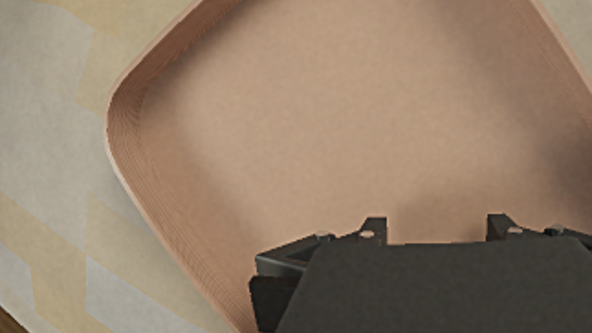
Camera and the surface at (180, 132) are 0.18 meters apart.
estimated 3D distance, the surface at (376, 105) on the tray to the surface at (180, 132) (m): 0.089
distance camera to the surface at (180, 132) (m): 0.18
